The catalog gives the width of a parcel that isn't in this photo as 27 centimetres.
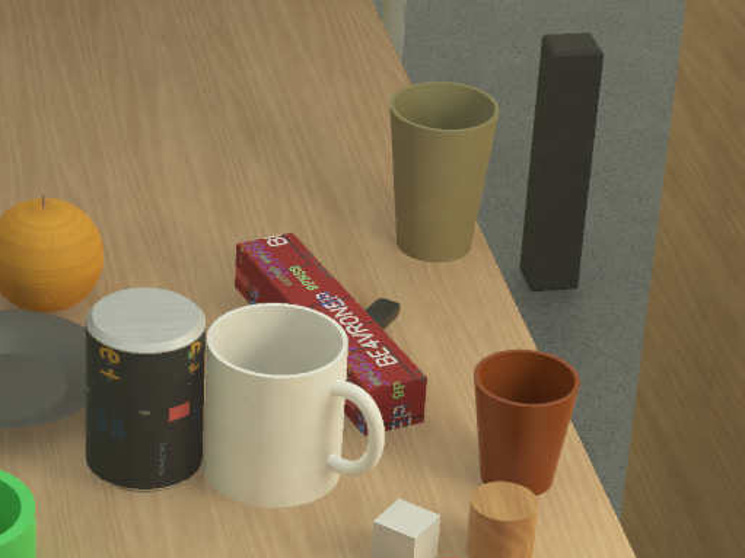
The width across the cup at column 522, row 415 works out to 6 centimetres.
